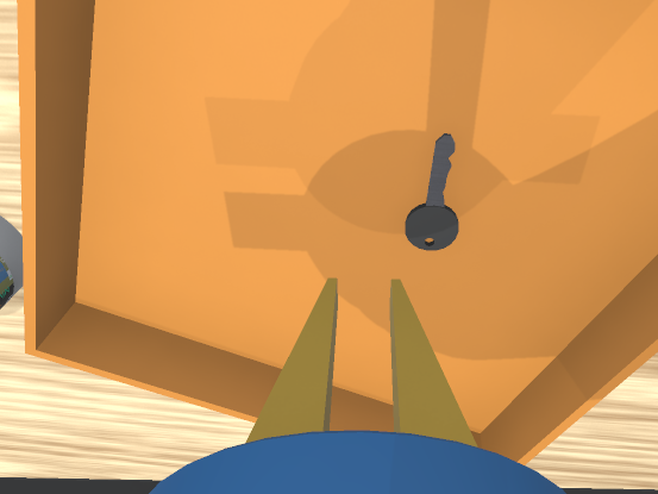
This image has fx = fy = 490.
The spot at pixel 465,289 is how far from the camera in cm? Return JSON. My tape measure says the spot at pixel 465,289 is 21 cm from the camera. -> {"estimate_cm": 21}
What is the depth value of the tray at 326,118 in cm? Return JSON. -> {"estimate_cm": 17.3}
